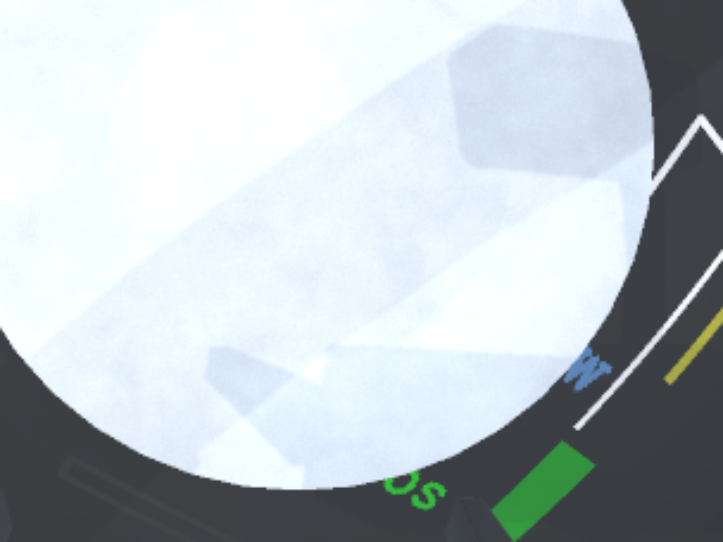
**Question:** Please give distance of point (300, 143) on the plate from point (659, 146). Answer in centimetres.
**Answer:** 13.7 centimetres

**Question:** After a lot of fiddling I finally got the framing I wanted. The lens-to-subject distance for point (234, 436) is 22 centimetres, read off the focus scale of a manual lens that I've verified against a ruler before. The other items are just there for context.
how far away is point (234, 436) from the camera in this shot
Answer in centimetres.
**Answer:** 22 centimetres

